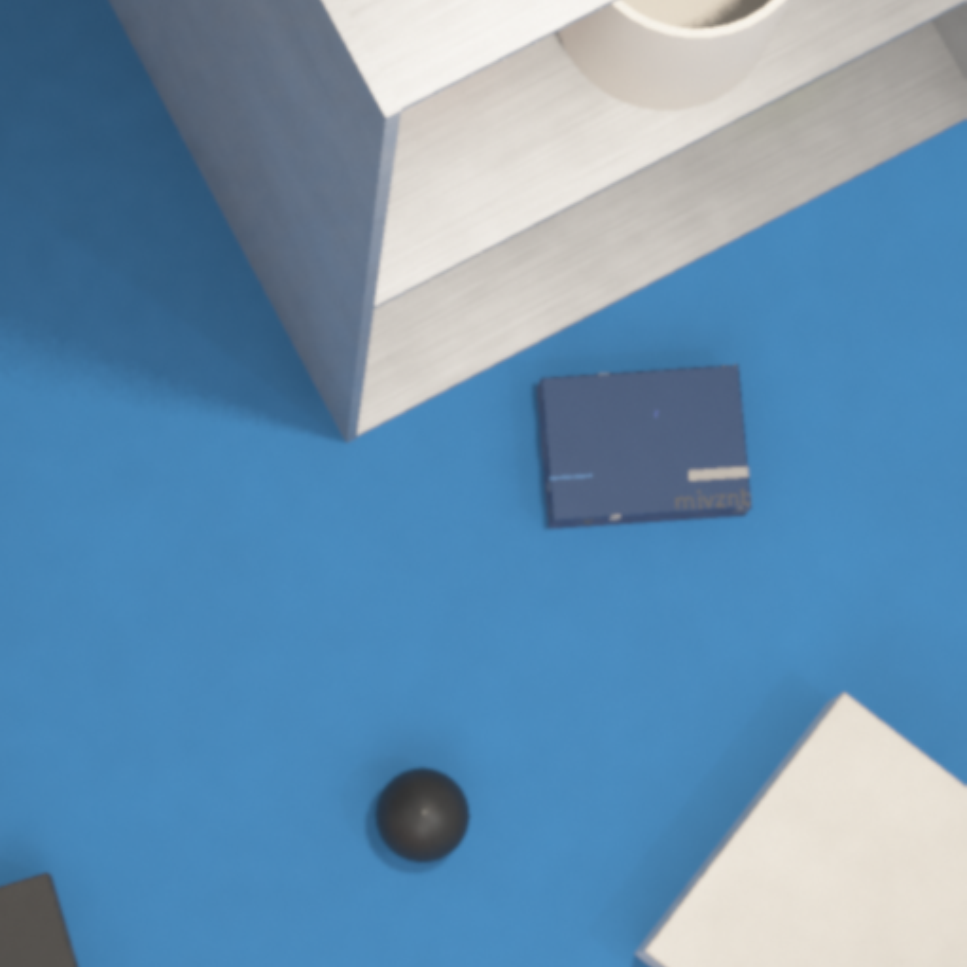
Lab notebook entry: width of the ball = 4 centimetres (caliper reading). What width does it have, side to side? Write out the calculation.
Physical size ≈ 4.0 cm (your figure)
Answer: 4.0 cm
